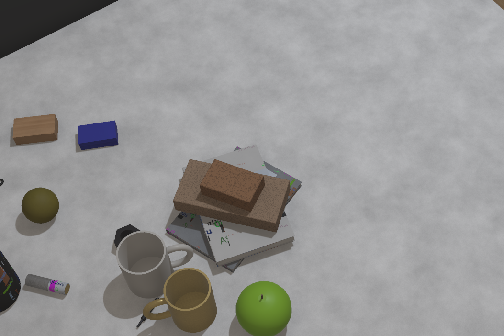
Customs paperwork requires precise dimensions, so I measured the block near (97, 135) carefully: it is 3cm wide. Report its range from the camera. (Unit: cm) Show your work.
True size ~ 3.0 cm (from the question)
Edges: (96, 123), (99, 147)
Apparent size = sqrt((99 - 96)**2 + (147 - 123)**2) = 24 px
Focal length ~ 860 px
Depth = focal length * true size / apparent size = 860 * 3.0 / 24 = 107.5 cm
